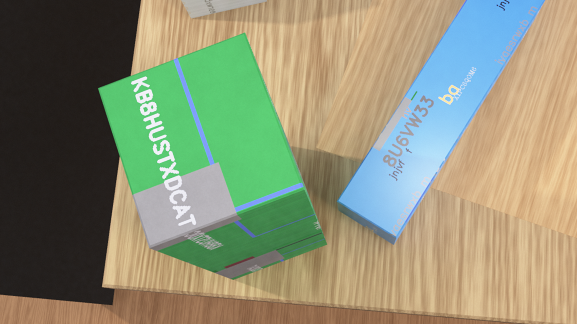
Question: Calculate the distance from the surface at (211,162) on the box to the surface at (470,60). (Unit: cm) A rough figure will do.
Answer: It comes to 23 cm.

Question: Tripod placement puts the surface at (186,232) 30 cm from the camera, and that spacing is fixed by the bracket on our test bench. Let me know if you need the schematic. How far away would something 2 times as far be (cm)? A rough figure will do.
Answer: Going by the figure you gave, it's 60 cm.

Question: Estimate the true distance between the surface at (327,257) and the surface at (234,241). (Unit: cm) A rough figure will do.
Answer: I get 15 cm.

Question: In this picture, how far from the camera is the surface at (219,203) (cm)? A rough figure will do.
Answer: The camera is 30 cm from the surface at (219,203).

